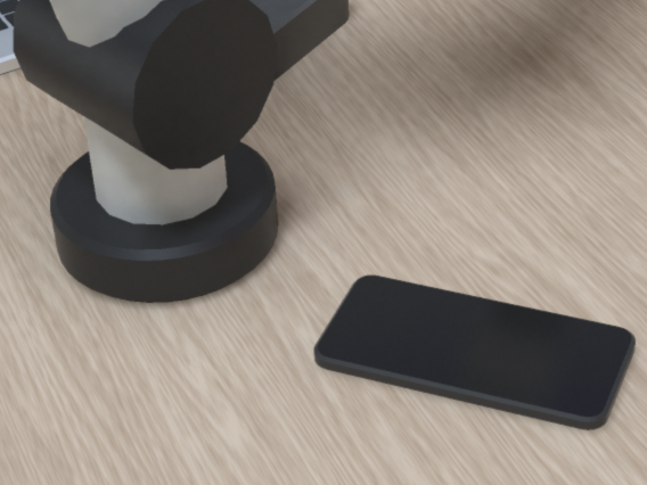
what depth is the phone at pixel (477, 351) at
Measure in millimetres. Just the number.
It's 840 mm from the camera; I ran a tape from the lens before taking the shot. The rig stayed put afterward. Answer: 840
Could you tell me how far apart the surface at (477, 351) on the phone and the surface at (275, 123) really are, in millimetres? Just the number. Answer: 247
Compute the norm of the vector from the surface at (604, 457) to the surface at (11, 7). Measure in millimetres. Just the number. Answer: 541
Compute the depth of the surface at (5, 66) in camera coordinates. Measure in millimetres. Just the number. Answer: 1083
